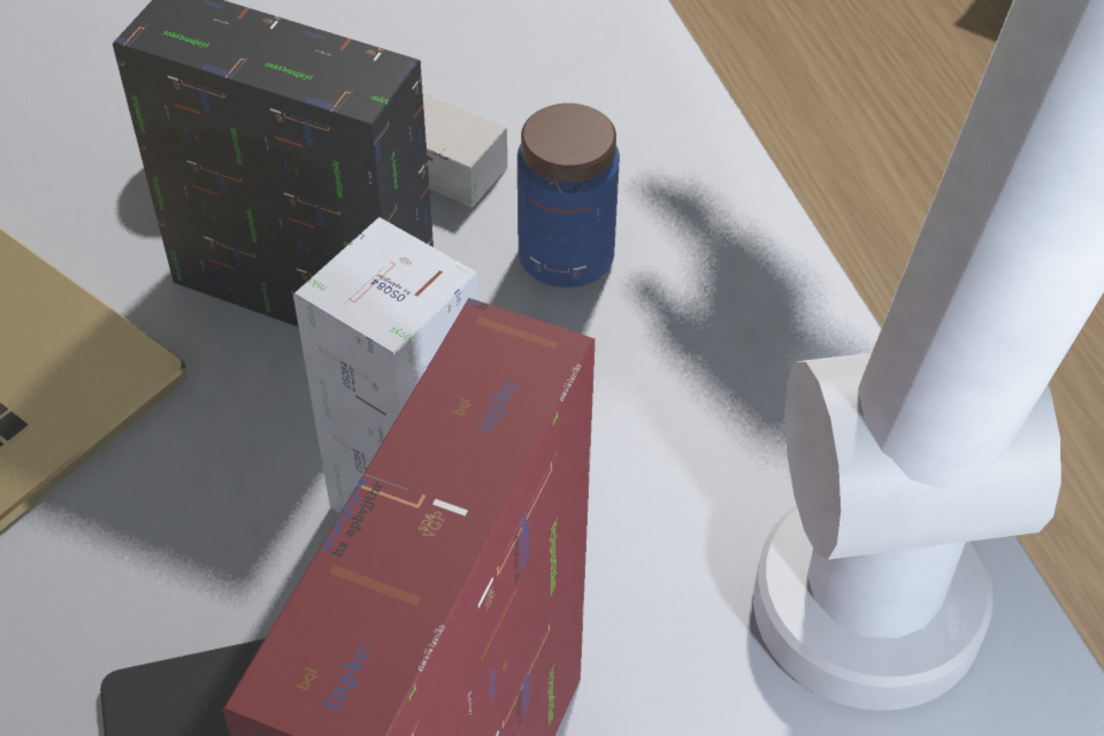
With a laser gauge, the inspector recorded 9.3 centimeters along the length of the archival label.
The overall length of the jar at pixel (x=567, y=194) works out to 12.2 centimeters.
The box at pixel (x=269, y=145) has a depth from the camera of 96.1 centimeters.
